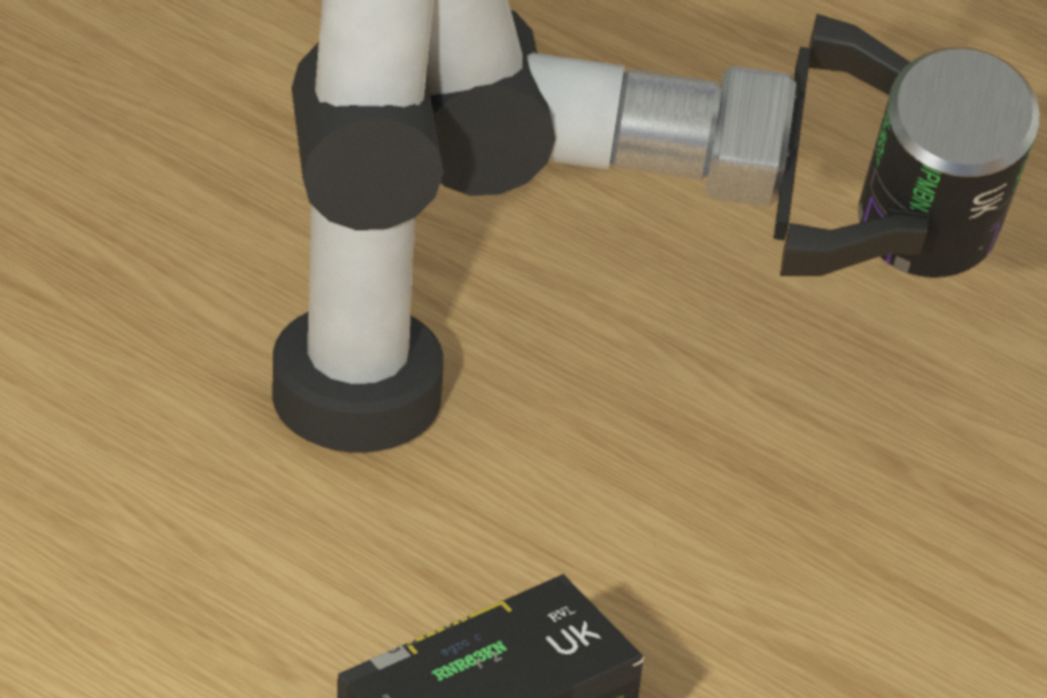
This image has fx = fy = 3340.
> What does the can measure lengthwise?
0.12 metres.
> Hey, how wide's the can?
0.07 metres.
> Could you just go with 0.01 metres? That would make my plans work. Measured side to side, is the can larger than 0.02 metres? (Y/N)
Y.
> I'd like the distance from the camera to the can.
1.62 metres.
